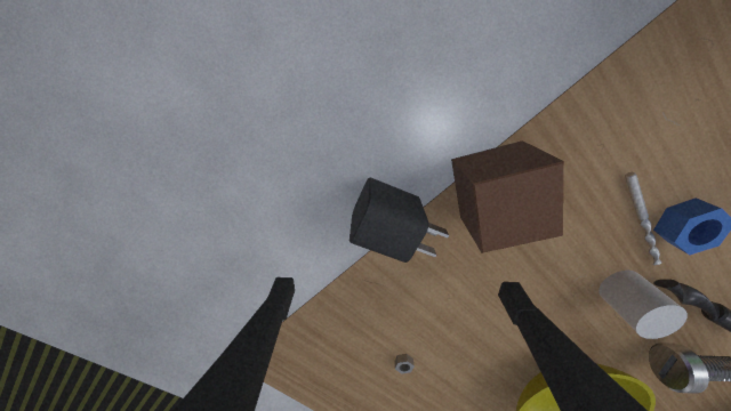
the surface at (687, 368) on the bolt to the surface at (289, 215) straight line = 0.27 m
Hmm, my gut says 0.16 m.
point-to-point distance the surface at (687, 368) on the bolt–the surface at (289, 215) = 0.27 m
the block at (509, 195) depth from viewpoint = 0.12 m
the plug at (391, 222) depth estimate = 0.13 m
